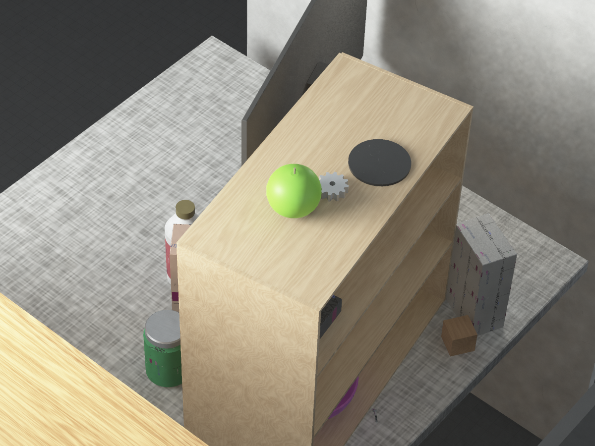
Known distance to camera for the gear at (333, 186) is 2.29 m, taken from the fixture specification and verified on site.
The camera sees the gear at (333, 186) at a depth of 2.29 m.
